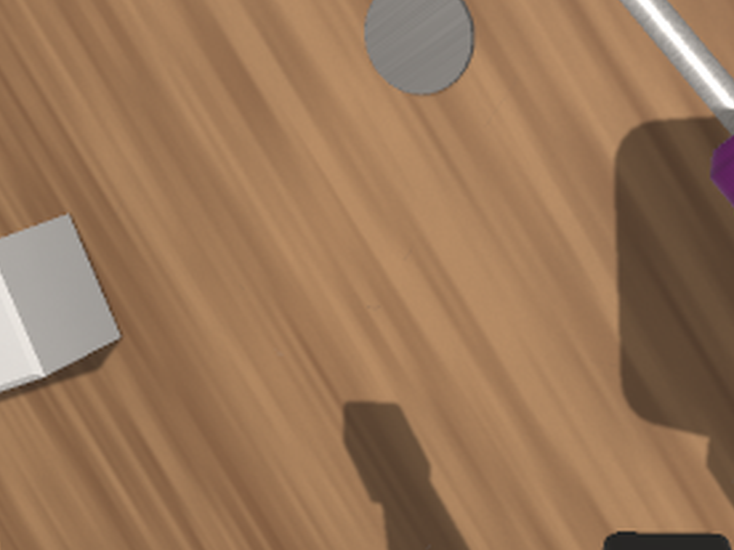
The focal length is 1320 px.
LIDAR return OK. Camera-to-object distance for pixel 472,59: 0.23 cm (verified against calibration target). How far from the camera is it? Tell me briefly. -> That 0.23 cm doesn't fit this picture. I'd estimate 0.235 m.
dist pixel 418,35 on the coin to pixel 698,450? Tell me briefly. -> I get 0.09 m.
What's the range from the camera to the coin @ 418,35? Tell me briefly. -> 0.236 m, roughly.
